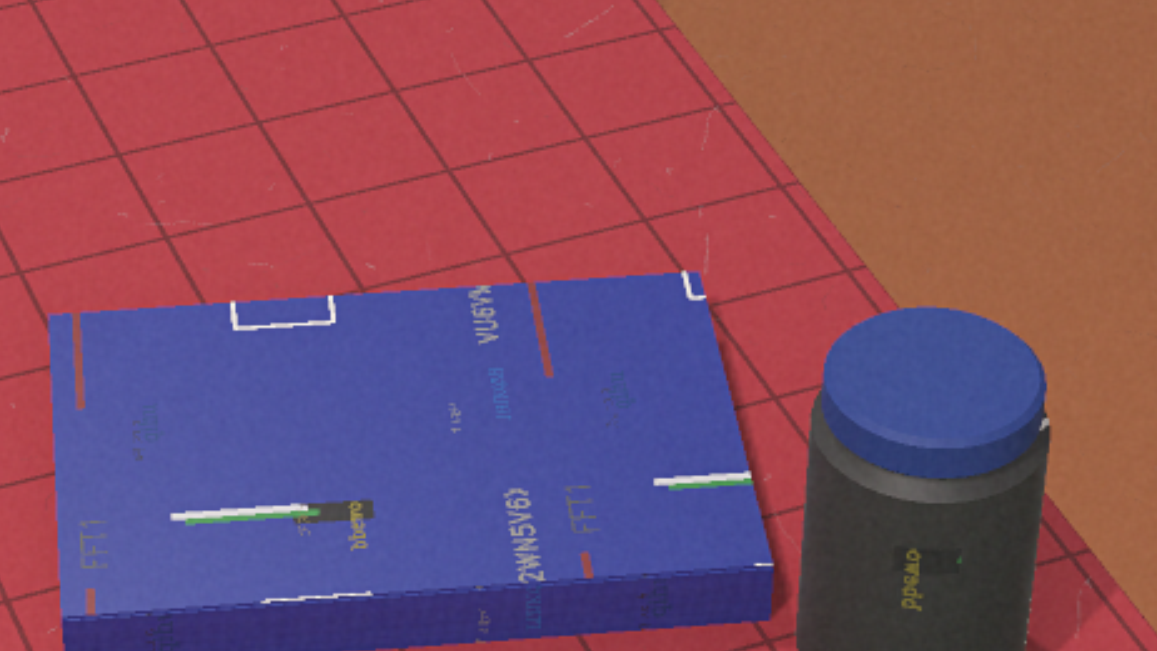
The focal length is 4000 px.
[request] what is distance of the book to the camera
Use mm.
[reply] roughly 1257 mm
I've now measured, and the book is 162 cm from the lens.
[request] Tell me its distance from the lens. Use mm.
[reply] 1620 mm
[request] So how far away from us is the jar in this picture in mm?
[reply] roughly 1474 mm
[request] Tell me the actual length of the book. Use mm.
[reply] roughly 279 mm
